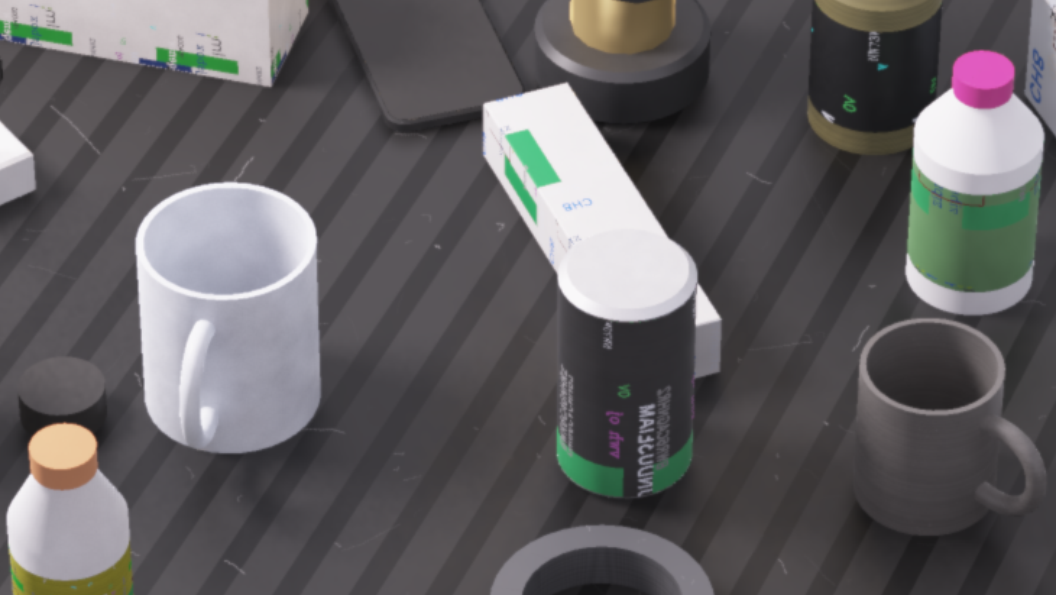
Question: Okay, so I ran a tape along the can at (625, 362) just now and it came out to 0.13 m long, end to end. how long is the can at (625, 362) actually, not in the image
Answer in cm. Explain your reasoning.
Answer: Real span ~ 13.0 cm (given)
No estimate is needed, so the answer is 13.0 cm.
